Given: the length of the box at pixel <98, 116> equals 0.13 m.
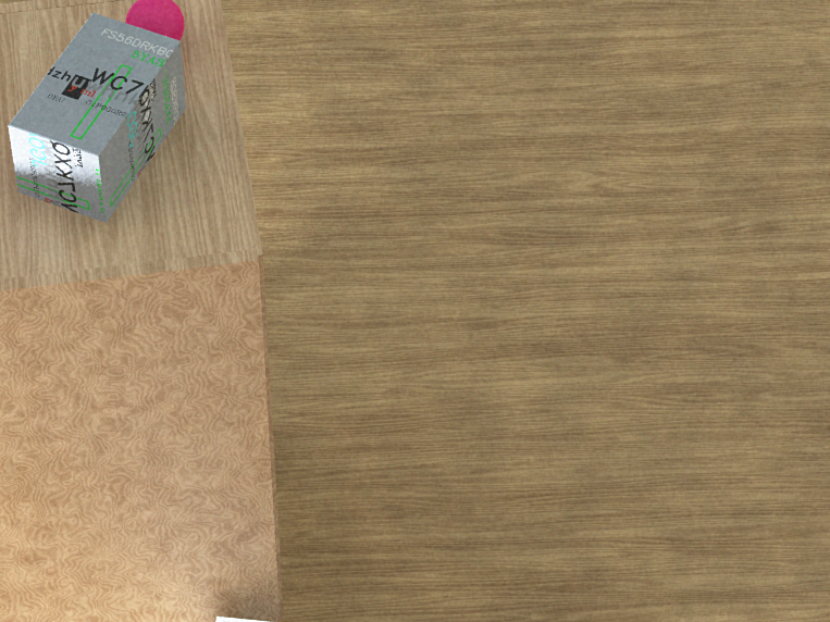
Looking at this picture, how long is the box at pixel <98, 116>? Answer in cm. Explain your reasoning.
True size ≈ 13.0 cm (from the question)
There's nothing to calculate: the length is 13.0 cm.
